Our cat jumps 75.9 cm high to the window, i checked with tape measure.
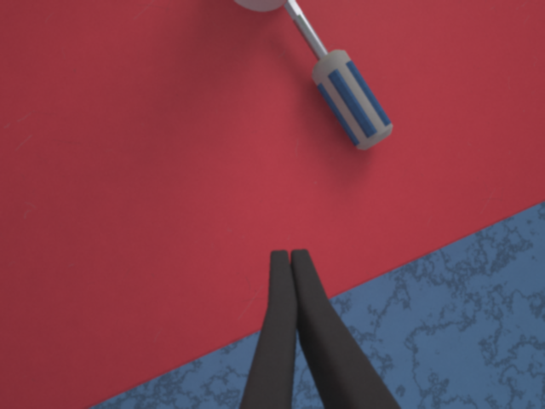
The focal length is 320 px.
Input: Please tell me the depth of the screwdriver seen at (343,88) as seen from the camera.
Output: approximately 16.8 cm
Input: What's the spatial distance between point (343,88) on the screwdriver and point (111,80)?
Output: approximately 11.9 cm
